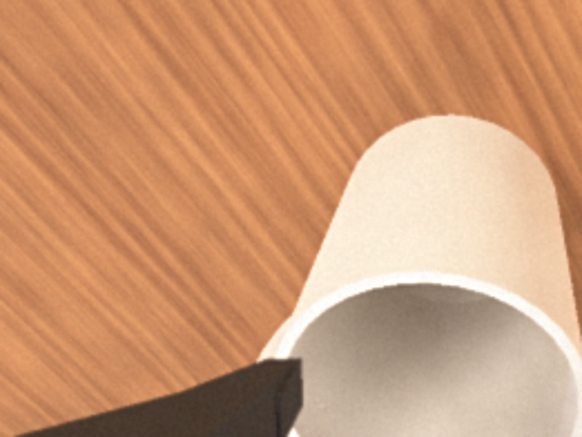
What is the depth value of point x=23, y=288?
Point x=23, y=288 sits 35.8 cm from the camera.
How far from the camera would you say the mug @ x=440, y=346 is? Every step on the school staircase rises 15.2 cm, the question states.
The depth at the mug @ x=440, y=346 is 27.1 cm.
